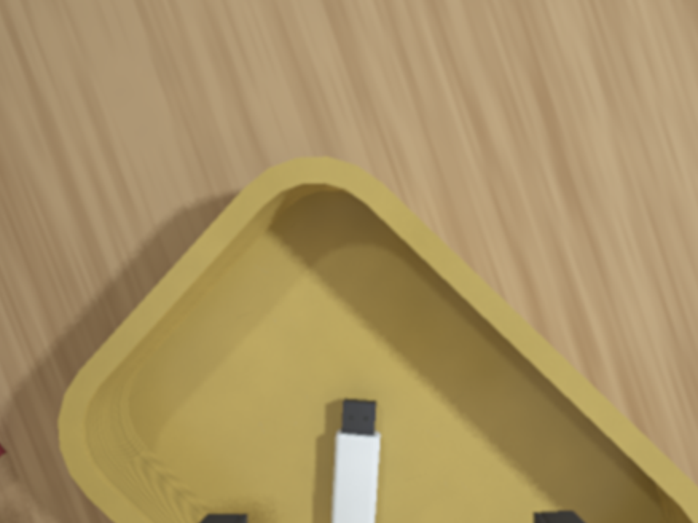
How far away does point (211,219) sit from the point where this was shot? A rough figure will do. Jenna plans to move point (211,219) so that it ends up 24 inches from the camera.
Approx. 9 inches
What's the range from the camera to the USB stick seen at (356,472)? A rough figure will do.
Approx. 8 inches
